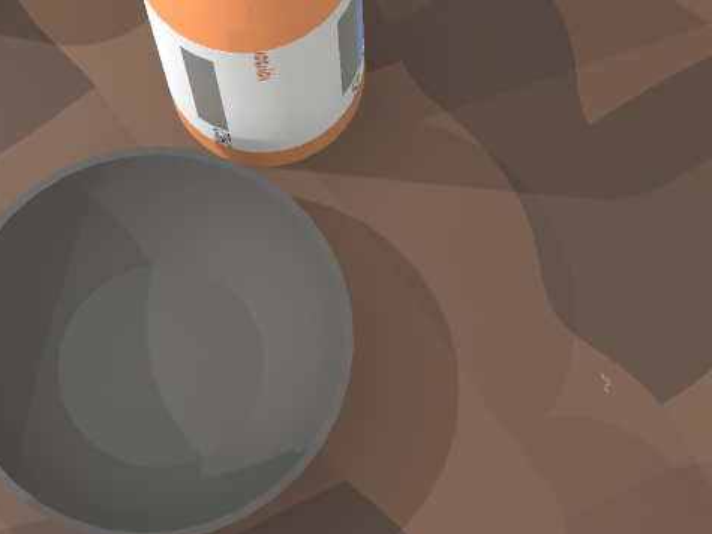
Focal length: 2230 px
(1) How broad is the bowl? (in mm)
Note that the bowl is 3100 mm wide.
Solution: 3100 mm can't be right. It looks like about 128 mm.
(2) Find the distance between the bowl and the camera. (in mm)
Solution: 745 mm
